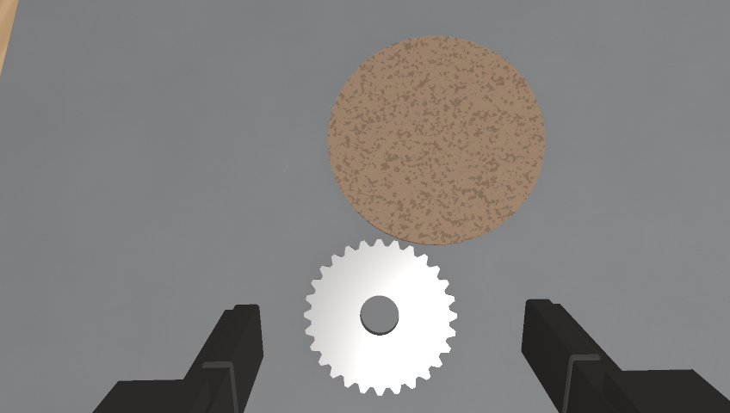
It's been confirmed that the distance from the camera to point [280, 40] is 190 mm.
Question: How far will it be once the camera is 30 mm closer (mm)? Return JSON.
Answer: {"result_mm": 160}

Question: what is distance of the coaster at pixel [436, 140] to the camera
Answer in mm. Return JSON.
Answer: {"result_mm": 175}

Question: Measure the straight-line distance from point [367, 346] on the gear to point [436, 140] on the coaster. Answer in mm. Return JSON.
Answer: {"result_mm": 85}

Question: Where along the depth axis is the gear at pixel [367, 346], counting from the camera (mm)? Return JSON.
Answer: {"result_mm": 163}

